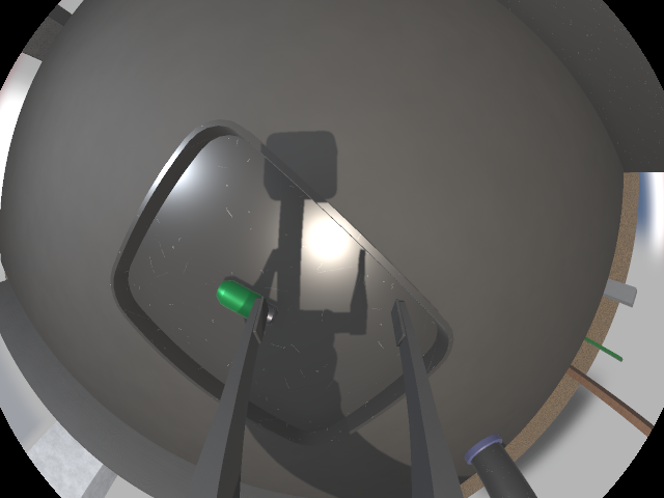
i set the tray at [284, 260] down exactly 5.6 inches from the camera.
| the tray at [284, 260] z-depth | 5.6 inches |
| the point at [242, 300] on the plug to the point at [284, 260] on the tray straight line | 1.4 inches |
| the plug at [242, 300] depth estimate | 5 inches |
